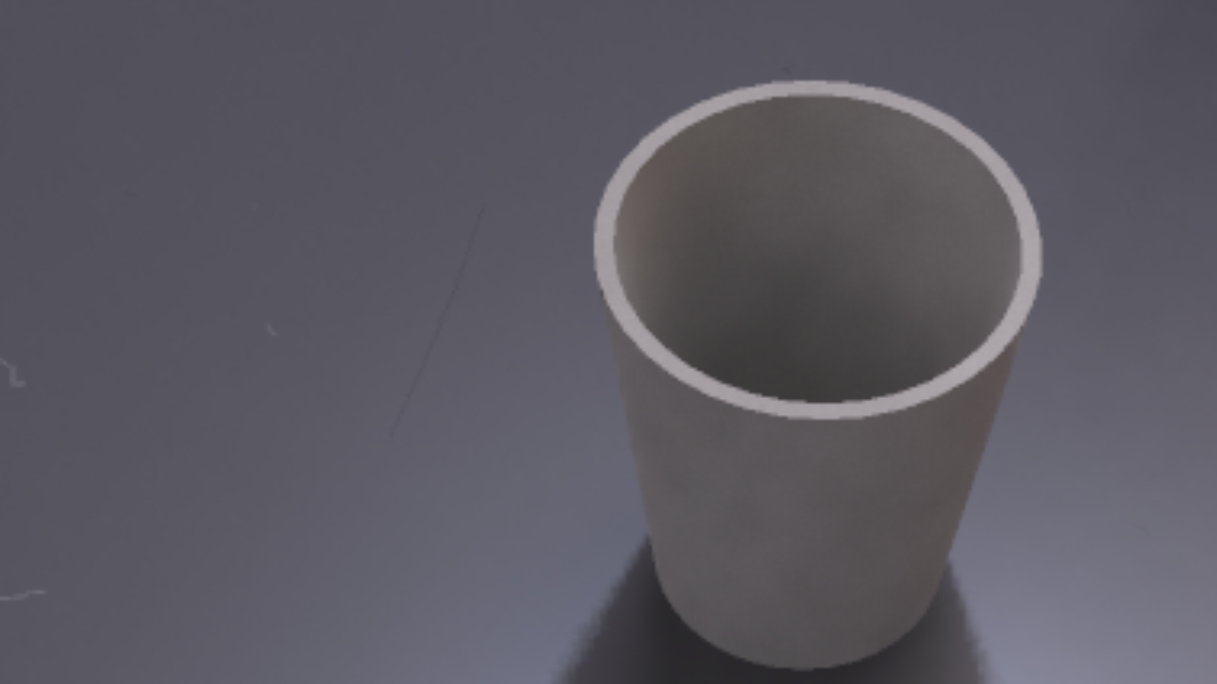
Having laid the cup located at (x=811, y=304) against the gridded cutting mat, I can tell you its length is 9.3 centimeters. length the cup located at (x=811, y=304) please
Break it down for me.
Actual size ≈ 9.3 cm (your figure)
Answer: 9.3 cm
